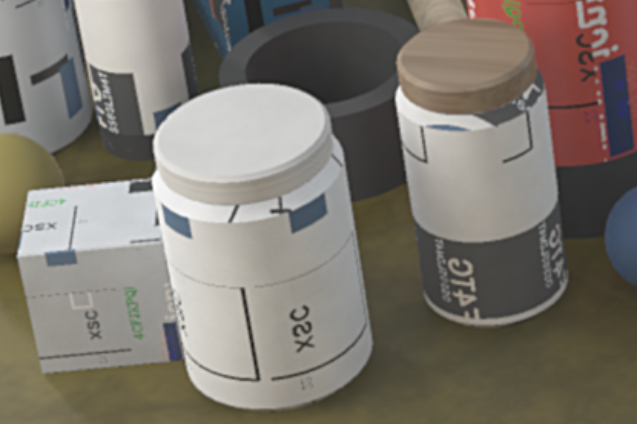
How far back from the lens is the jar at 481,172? 5ft
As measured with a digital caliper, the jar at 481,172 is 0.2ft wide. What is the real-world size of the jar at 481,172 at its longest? 0.4ft
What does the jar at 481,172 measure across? 0.2ft
